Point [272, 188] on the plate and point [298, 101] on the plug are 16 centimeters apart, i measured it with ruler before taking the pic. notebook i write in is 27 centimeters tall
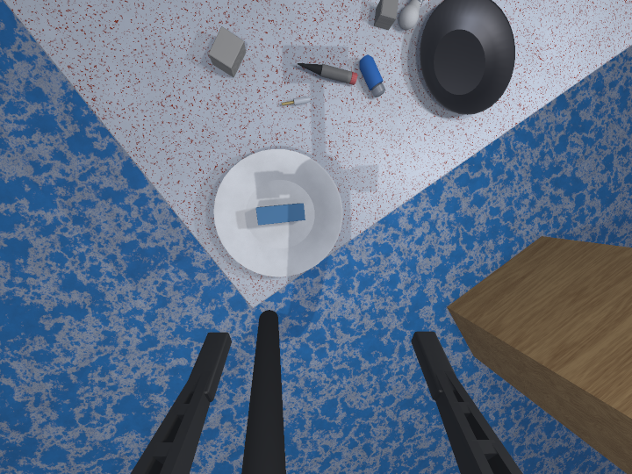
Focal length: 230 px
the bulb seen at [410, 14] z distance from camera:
40.3 centimeters
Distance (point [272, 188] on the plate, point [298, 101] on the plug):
16 centimeters
